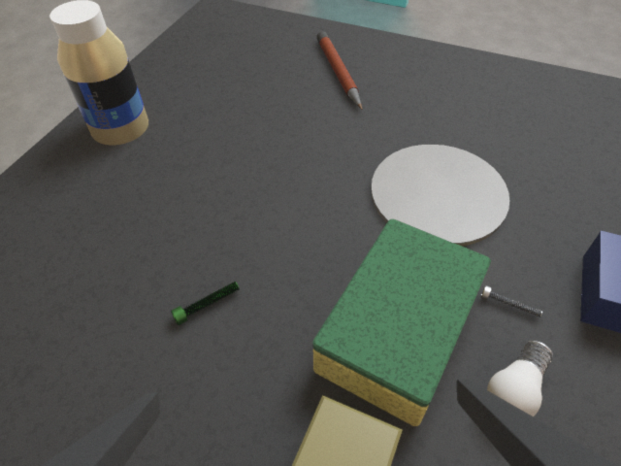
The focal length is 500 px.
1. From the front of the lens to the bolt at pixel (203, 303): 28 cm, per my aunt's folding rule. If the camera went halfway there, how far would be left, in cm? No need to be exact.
14 cm.
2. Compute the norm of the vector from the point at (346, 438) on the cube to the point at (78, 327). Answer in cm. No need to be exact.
17 cm.
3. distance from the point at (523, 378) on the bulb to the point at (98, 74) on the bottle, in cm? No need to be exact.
31 cm.
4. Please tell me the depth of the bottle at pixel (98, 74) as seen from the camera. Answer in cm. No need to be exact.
33 cm.
